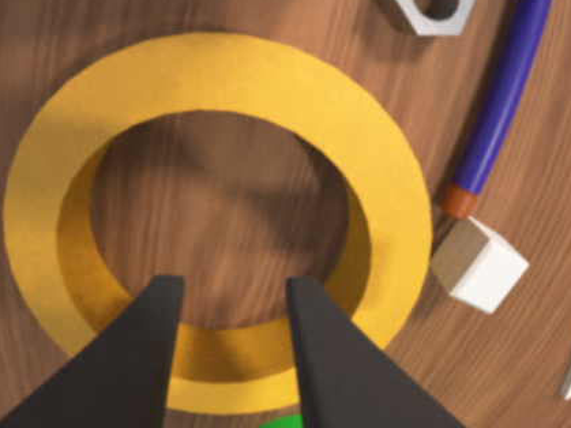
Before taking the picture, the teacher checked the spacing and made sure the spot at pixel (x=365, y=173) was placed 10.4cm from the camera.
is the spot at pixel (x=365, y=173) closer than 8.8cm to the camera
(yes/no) No
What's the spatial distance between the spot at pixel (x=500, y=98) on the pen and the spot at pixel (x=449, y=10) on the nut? Straight line: 3.4cm.
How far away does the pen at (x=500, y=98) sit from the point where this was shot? 11.8cm from the camera.
